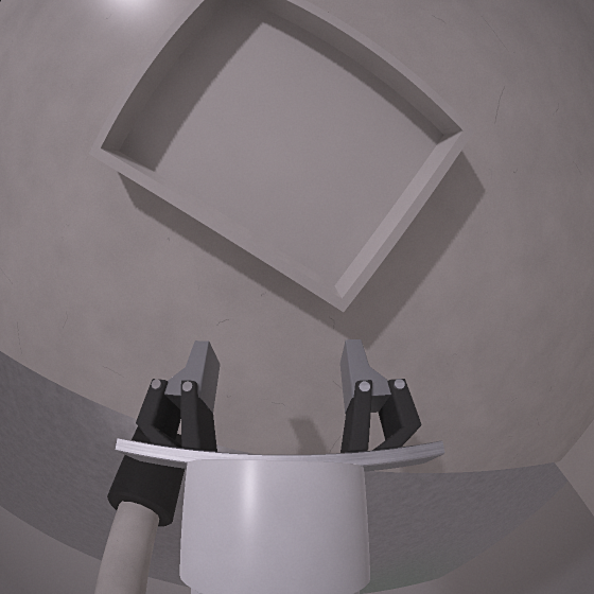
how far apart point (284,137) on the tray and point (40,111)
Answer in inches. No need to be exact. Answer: 7 inches or so.
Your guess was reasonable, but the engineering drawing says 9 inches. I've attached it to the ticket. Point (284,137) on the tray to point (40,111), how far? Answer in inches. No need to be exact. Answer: From what you told me, 9 inches.
